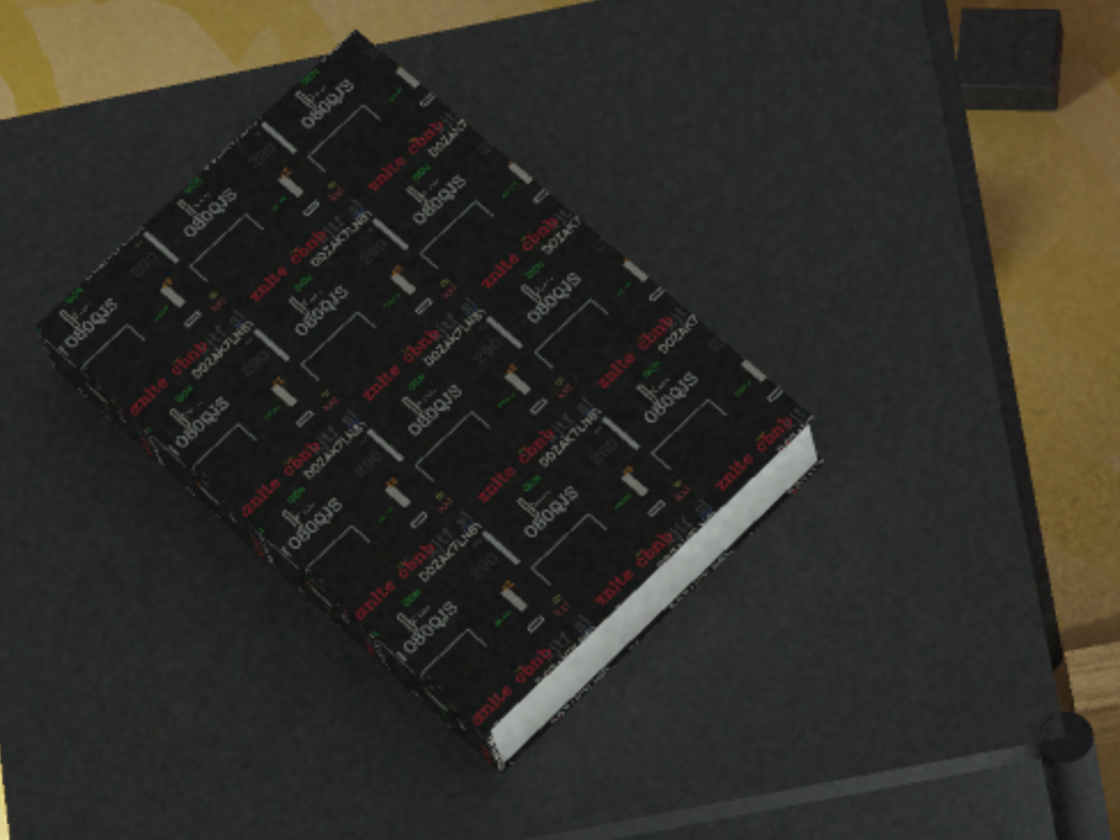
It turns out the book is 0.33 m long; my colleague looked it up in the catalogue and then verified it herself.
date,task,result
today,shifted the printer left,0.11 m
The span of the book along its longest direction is 0.33 m.
